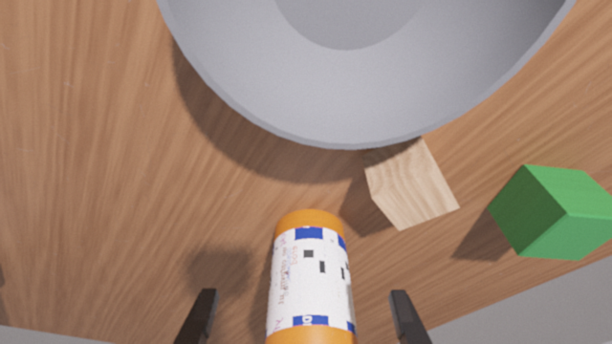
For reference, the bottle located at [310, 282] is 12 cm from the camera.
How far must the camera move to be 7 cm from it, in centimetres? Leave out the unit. 5
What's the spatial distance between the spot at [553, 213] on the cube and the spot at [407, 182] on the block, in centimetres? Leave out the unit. 6.5
